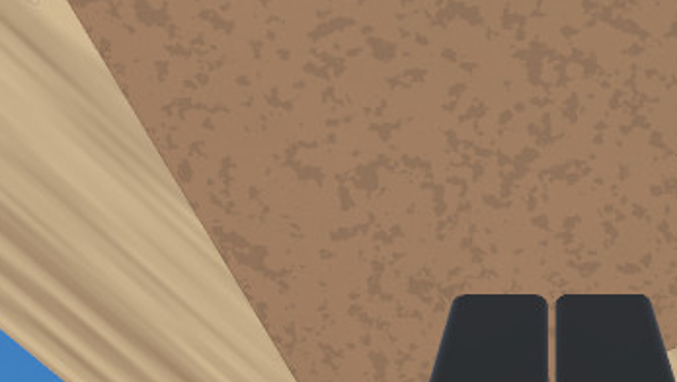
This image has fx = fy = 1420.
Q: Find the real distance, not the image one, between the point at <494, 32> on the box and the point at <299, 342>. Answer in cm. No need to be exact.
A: 7 centimeters.
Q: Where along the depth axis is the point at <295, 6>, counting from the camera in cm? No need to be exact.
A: 23 centimeters.
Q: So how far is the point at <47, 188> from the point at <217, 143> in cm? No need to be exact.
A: 13 centimeters.
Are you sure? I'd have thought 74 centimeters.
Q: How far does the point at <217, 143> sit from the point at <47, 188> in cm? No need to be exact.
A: 13 centimeters.
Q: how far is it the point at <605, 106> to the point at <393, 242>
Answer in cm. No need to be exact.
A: 4 centimeters.
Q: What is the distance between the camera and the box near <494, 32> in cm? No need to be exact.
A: 23 centimeters.
